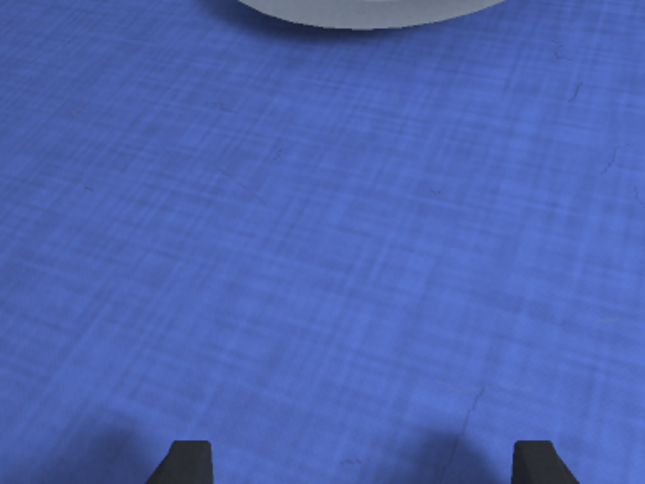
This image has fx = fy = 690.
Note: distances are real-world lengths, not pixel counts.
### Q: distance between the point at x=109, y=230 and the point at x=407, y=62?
110 mm

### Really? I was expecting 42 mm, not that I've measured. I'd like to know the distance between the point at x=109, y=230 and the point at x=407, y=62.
110 mm

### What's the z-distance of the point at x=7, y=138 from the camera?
234 mm

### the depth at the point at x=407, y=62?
229 mm

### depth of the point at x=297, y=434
154 mm

